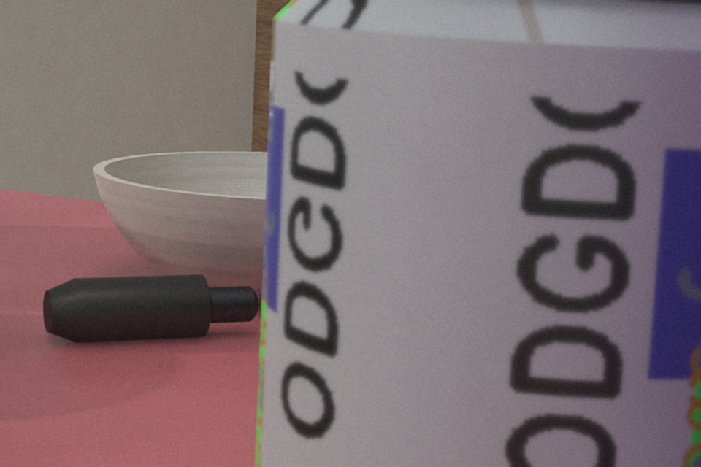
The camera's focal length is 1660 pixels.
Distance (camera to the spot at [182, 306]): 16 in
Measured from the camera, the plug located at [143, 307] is 16 in away.
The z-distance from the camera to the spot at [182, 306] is 16 in.
